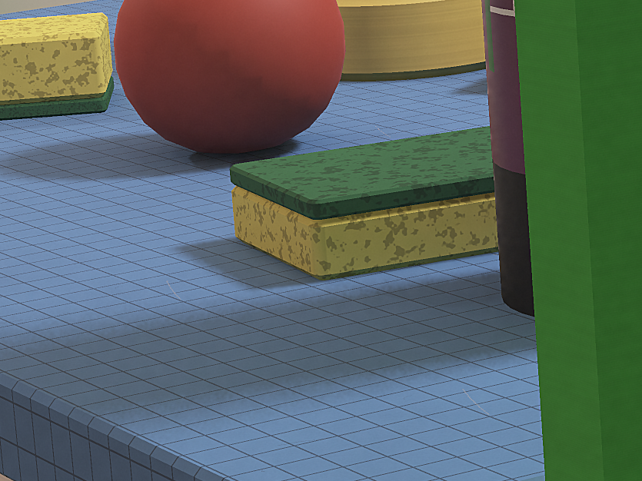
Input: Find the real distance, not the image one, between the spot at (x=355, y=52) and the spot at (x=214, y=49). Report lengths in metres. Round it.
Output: 0.18m
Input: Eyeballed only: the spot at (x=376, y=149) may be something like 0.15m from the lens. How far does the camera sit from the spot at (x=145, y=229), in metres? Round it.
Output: 1.03m
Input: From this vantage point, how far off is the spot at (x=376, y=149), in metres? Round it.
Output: 1m
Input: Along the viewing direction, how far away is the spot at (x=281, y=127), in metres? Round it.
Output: 1.12m
